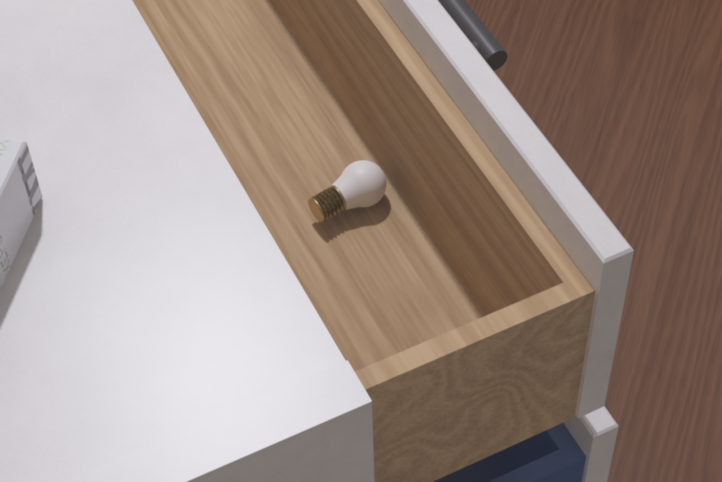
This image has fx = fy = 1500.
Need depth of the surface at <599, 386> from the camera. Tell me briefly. 57.2 cm, roughly.
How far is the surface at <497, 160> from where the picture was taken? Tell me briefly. Approximately 56 cm.
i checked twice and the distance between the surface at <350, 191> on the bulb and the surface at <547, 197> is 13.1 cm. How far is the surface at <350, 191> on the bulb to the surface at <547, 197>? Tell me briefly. 13.1 cm
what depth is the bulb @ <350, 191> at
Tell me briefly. Depth: 65.6 cm.
